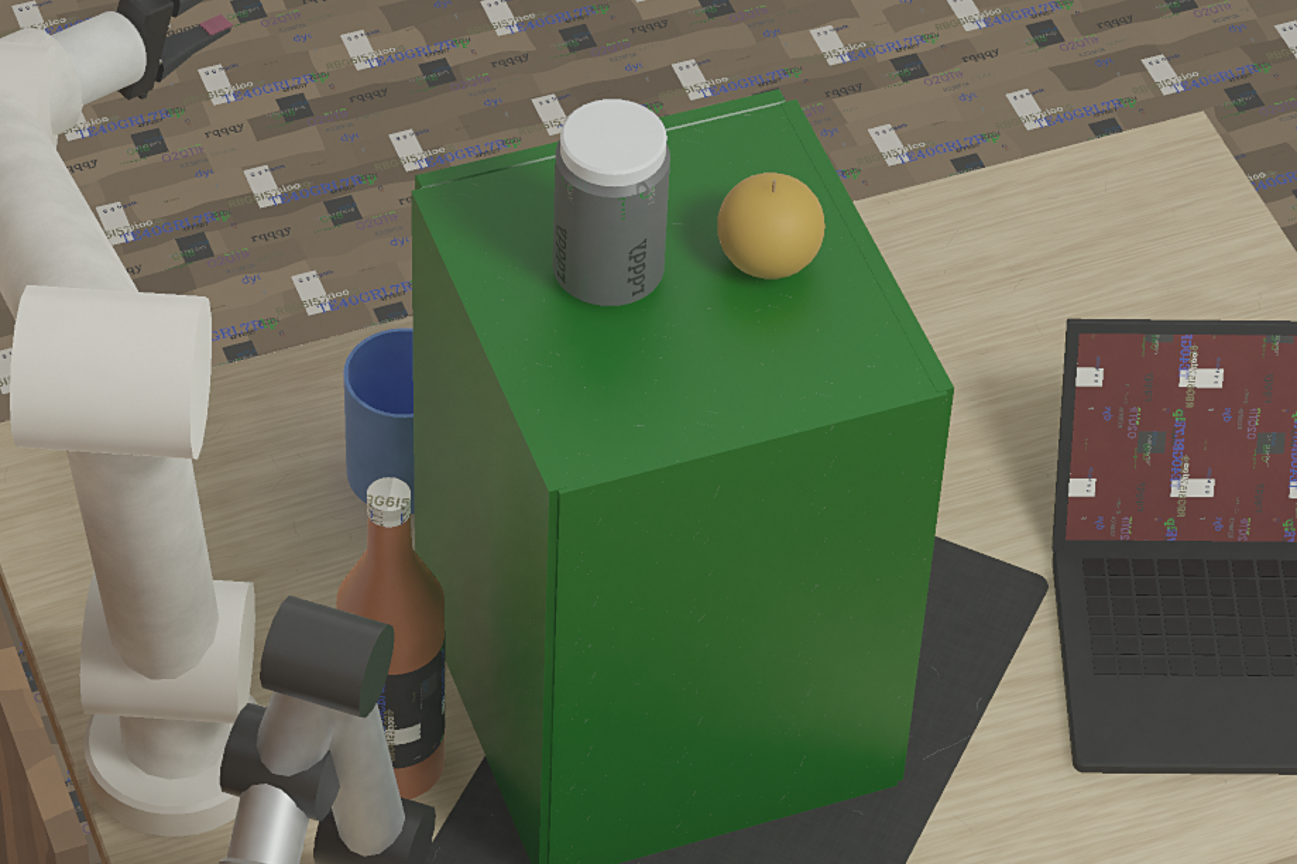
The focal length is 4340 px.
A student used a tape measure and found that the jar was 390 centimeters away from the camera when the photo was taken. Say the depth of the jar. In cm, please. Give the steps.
Distance ≈ 390.0 cm (as stated)
So the depth is 390.0 cm.
